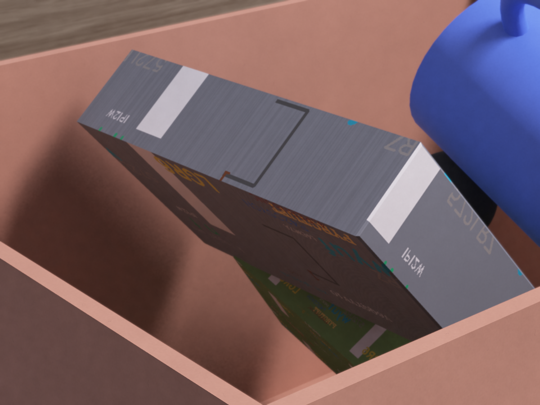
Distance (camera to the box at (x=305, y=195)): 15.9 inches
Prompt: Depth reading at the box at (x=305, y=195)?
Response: 15.9 inches.

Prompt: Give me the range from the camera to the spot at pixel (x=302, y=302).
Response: 20 inches.

